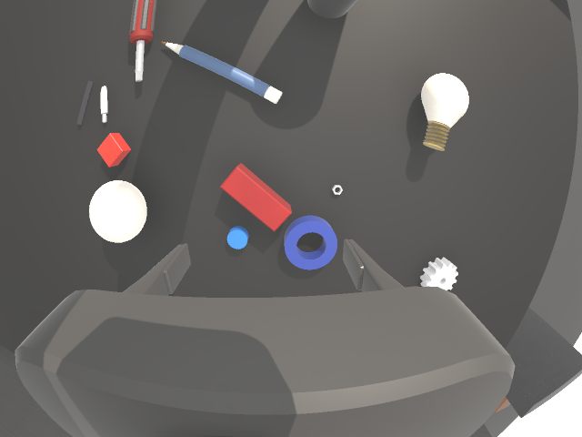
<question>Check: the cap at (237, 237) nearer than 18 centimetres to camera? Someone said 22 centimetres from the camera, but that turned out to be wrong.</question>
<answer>no</answer>
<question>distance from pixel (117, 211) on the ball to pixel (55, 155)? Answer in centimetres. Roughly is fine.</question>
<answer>Around 17 centimetres, point to point.</answer>
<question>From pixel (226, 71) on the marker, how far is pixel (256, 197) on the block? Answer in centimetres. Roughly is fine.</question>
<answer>My estimate is 13 centimetres.</answer>
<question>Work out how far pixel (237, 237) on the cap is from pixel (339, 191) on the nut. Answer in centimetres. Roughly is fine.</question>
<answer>~12 centimetres</answer>
